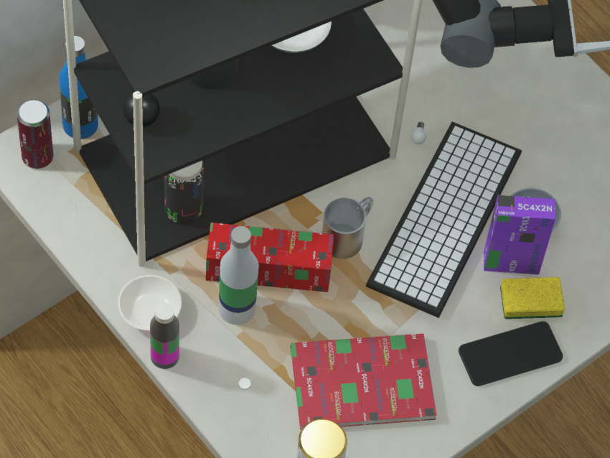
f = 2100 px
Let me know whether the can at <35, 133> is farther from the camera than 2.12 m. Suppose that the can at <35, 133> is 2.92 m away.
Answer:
yep
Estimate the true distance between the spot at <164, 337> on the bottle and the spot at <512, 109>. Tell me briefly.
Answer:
0.67 m
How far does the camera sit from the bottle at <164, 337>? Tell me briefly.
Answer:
It's 2.77 m away.
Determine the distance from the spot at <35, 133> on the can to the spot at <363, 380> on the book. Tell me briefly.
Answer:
It comes to 0.57 m.
